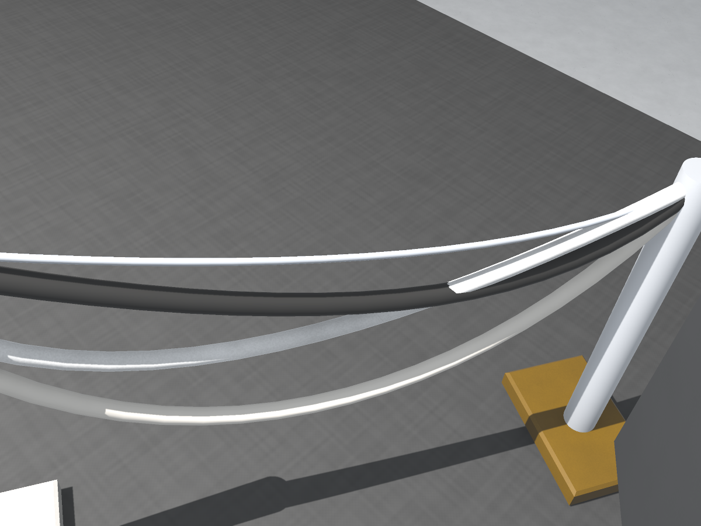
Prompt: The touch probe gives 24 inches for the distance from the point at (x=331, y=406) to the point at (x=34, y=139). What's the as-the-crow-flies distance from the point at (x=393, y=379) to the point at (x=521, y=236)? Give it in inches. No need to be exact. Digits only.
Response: 5

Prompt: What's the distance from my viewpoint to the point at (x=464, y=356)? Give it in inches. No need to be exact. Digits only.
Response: 21

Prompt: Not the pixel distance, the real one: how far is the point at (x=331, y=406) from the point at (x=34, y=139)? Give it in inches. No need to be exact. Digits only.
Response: 24

